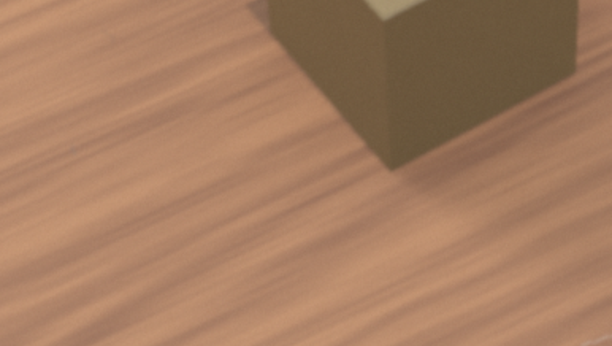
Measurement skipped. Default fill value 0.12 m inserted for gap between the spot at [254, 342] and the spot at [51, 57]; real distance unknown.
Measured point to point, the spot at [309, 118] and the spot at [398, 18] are 0.063 m apart.
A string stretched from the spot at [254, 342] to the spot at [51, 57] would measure 0.109 m.
